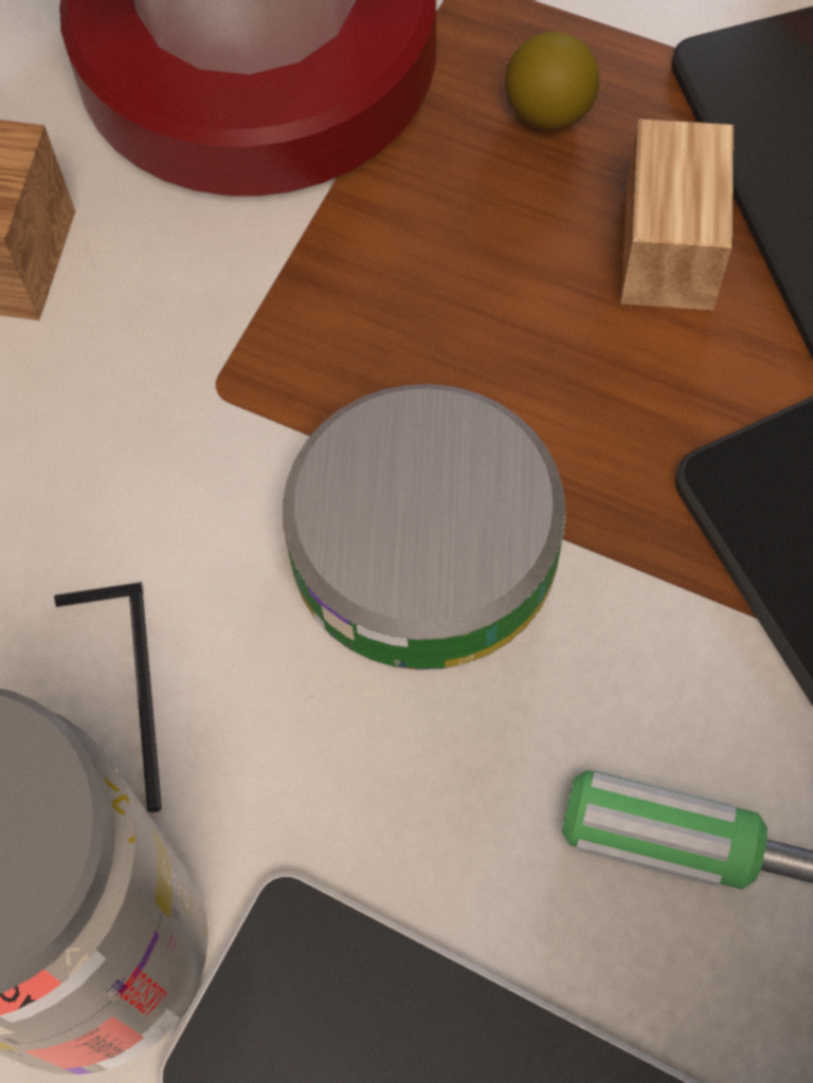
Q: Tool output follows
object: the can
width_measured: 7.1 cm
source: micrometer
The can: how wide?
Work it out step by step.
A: True span = 7.1 cm (given)
So the width is 7.1 cm.
